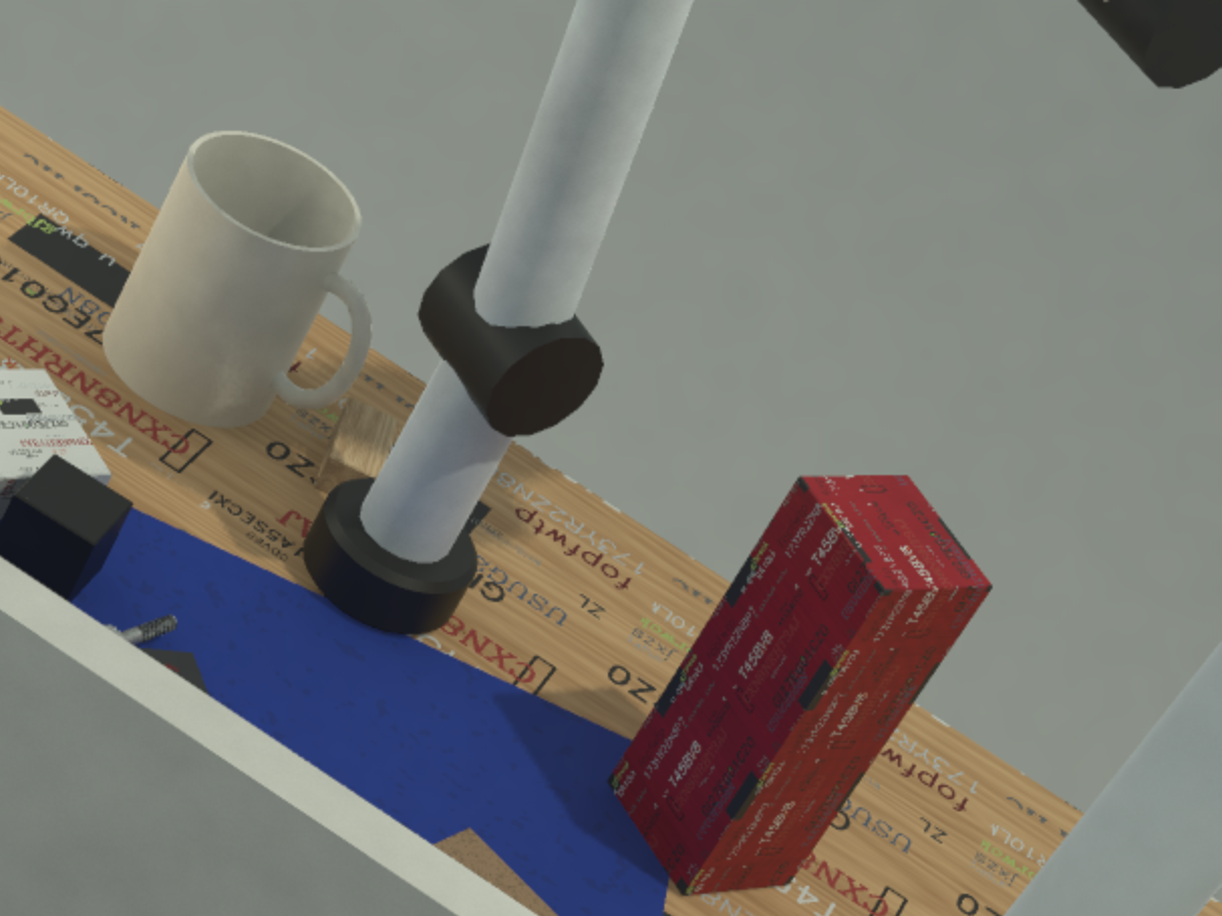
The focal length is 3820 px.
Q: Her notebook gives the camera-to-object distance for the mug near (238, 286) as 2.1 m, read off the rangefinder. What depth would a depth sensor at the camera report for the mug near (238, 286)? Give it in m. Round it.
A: 2.1
